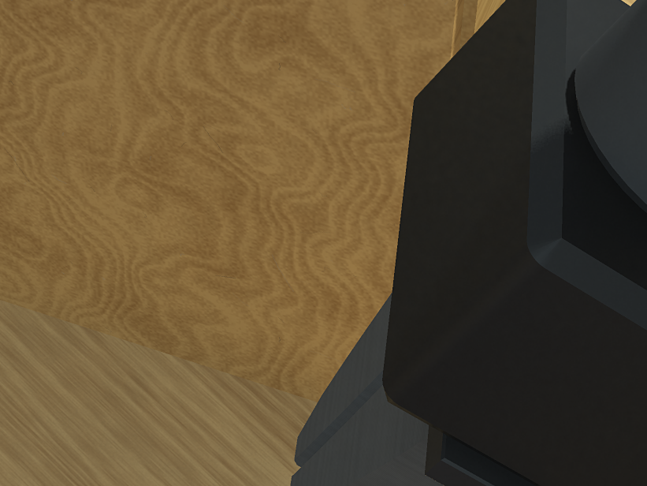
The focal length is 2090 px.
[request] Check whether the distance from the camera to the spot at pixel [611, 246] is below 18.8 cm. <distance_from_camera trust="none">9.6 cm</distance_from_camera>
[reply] nope
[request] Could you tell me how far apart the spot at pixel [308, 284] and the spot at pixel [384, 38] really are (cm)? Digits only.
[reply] 11.9
